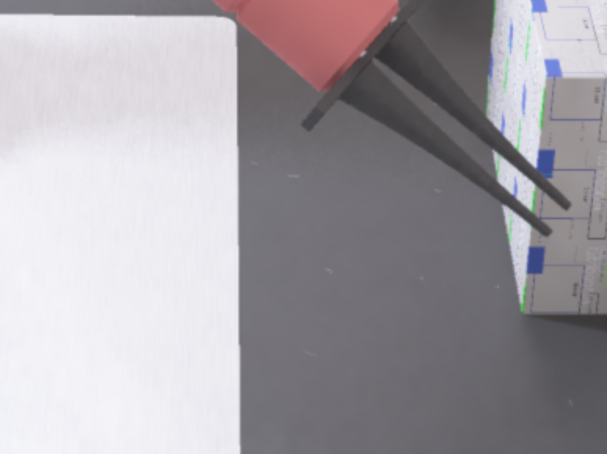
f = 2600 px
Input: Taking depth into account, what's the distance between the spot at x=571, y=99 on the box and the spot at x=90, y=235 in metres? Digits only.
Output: 0.31
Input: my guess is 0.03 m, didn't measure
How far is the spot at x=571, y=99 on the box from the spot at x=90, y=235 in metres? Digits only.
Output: 0.31
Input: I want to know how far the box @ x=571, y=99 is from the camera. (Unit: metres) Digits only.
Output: 1.41
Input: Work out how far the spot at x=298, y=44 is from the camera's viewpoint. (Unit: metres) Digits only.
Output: 1.27
